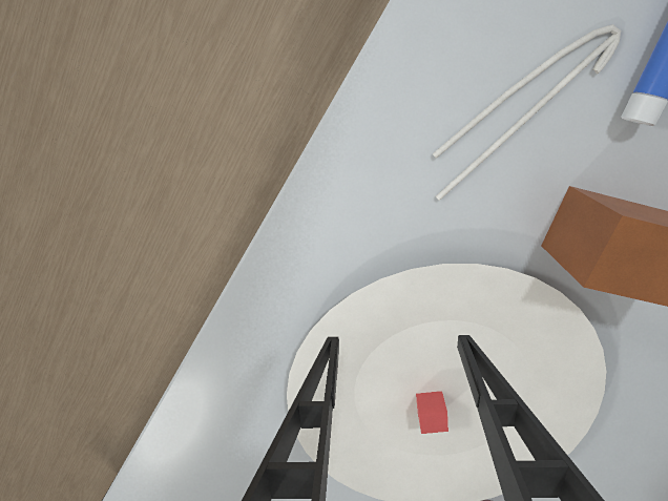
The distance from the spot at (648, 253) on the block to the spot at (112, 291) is 114.9 cm.
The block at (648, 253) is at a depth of 20.3 cm.
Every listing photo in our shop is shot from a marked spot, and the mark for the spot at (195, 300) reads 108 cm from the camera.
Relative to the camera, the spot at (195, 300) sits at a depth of 108 cm.
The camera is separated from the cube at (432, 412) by 29.9 cm.
